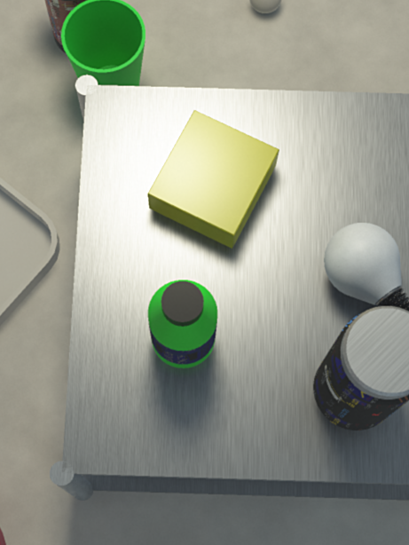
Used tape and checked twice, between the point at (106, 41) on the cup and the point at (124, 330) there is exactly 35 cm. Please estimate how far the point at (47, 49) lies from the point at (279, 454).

~52 cm

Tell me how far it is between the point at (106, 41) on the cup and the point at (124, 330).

35 cm

